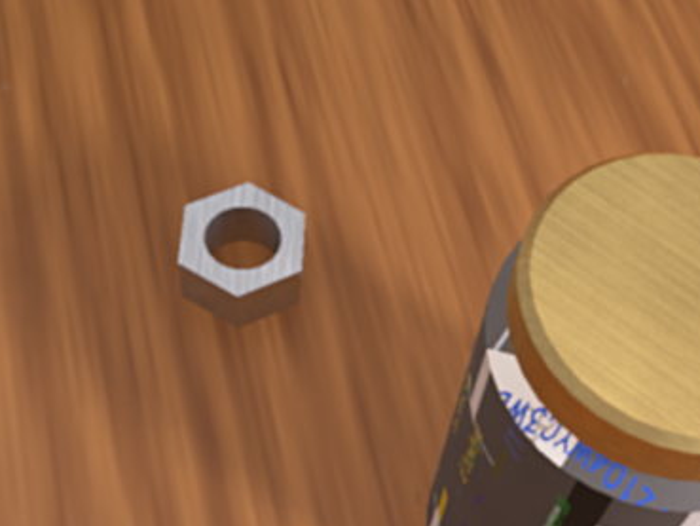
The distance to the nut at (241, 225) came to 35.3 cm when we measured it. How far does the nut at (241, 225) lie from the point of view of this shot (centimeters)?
35.3 cm.

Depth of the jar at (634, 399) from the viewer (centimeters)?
20.2 cm.

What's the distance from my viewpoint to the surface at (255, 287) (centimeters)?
33.2 cm.

